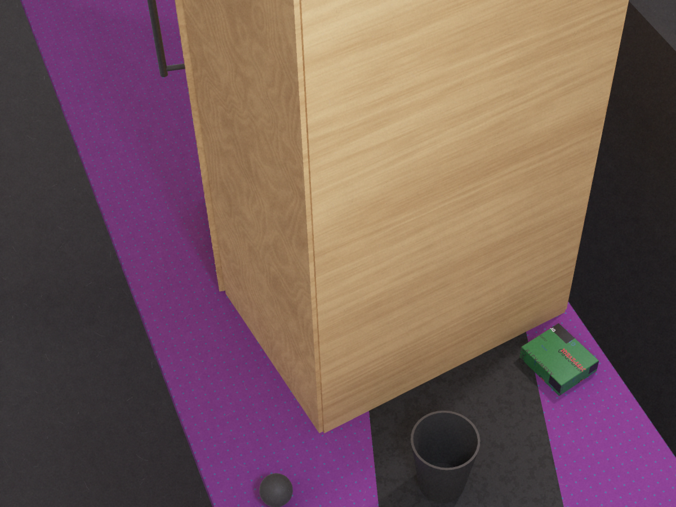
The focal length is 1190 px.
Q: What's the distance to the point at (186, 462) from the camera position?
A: 242.6 cm
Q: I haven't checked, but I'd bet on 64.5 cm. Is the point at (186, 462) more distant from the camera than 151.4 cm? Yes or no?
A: Yes
